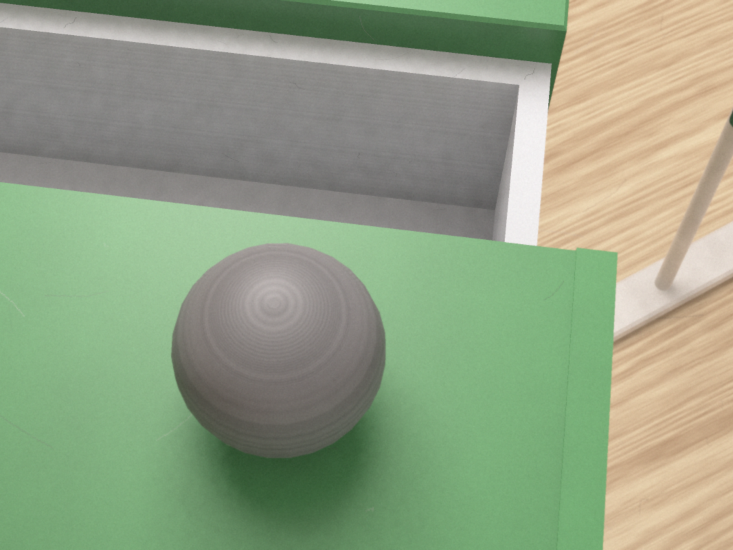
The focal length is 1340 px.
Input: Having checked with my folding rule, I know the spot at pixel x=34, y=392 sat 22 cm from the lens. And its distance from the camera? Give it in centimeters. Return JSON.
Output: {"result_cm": 22}
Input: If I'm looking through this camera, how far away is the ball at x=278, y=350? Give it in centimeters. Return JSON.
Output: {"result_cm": 19}
